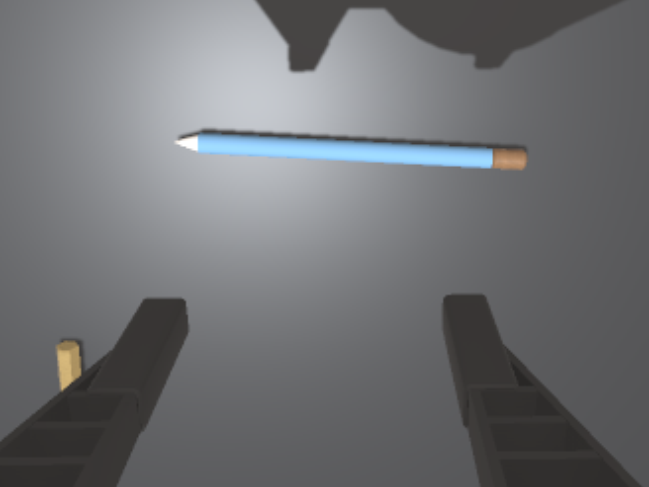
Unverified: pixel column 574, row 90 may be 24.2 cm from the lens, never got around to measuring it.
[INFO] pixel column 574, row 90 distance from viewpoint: 25.8 cm
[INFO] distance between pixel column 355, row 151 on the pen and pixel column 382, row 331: 8.3 cm
